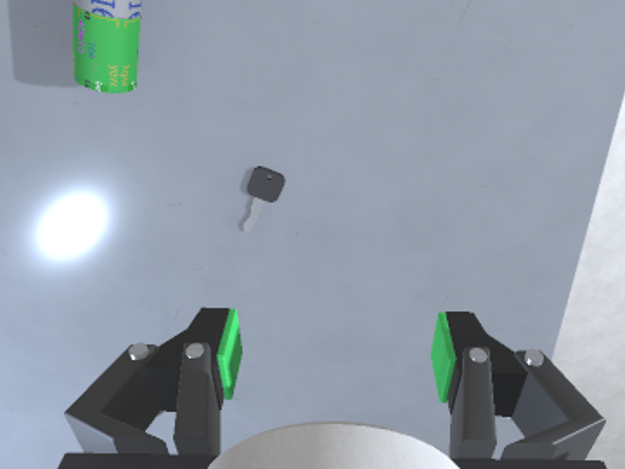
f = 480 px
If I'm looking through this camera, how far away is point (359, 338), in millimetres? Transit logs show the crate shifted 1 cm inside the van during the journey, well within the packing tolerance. 423
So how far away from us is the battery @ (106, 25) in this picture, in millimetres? 250
